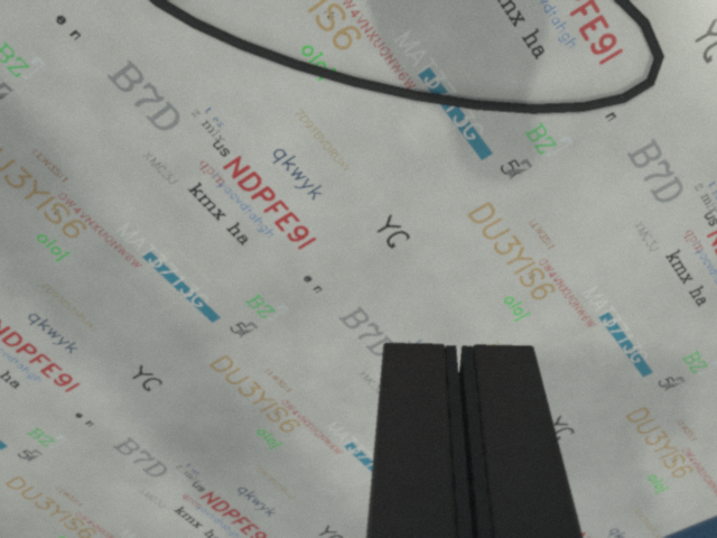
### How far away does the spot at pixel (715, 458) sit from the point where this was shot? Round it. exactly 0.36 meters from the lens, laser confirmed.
0.36 meters

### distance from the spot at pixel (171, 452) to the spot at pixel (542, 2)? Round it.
0.22 meters

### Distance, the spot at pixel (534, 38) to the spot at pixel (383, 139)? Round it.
0.05 meters

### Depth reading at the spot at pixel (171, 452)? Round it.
0.36 meters

